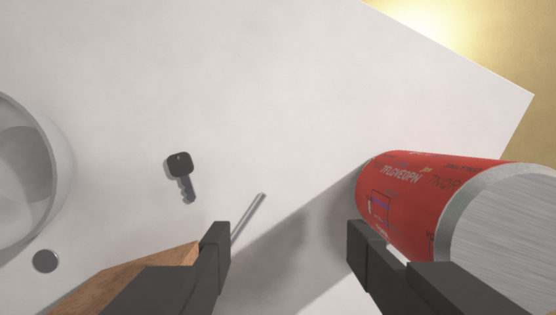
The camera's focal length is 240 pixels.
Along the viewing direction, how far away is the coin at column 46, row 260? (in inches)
About 8.1 inches
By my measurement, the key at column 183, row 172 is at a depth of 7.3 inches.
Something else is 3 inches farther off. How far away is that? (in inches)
10.3 inches
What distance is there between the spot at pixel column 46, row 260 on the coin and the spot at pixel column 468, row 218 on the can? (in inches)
About 11 inches
